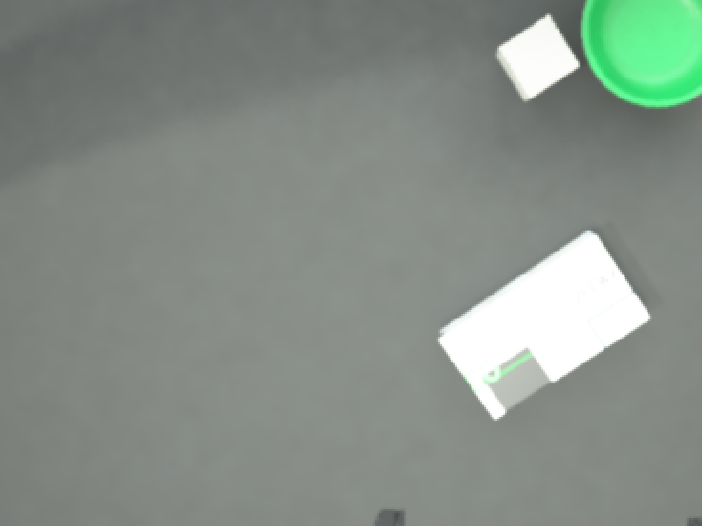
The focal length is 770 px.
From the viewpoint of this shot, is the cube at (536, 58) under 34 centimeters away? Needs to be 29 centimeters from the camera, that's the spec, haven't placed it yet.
no

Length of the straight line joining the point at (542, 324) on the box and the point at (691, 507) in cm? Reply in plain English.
Straight-line distance, the point at (542, 324) on the box to the point at (691, 507): 16 centimeters.

